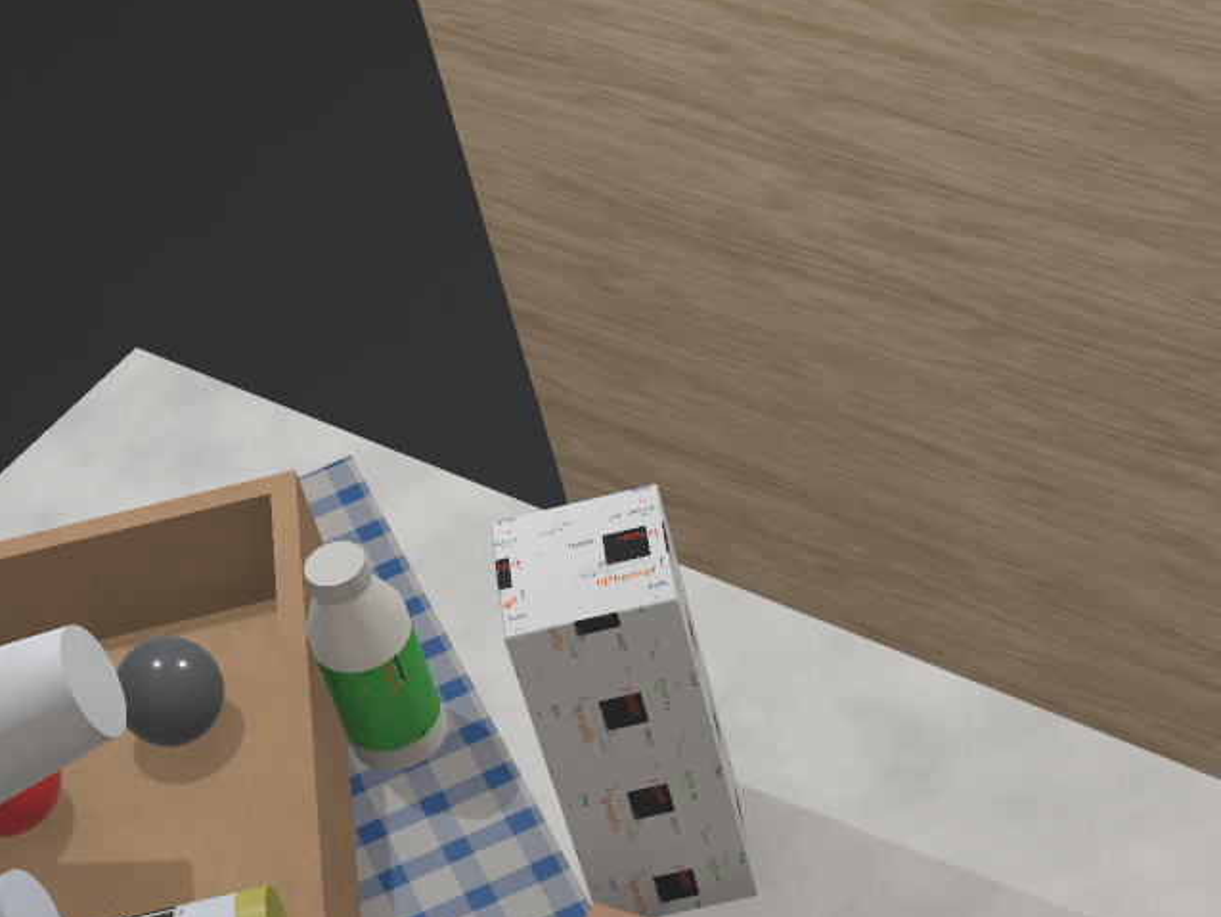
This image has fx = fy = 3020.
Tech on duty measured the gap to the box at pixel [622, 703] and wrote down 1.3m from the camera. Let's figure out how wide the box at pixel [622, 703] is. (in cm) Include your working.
Distance from the camera ≈ 130.0 cm, as given
Opposite edges: (537, 732), (709, 686)
Span in pixels = √((709 - 537)² + (732 - 686)²) = 178 px
Physical span = distance from the camera · span in pixels / focal length = 130.0 · 178 / 3020 = 7.7 cm
